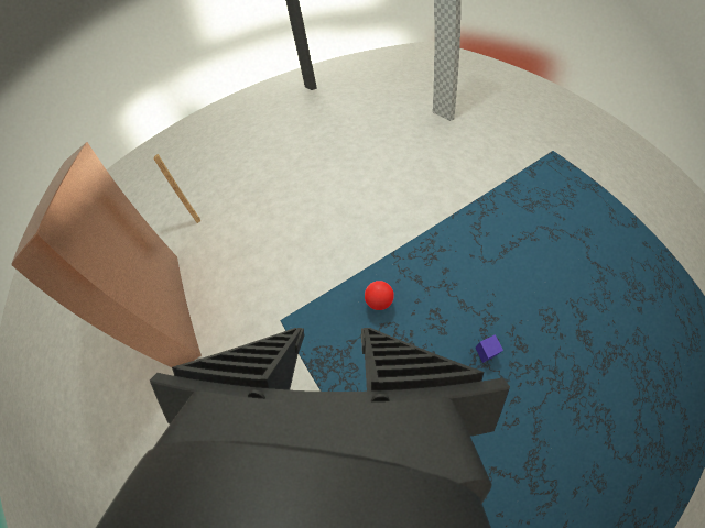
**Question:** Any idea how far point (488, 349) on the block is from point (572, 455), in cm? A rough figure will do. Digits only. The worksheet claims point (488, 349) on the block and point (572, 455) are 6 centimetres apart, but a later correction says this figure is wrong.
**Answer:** 27

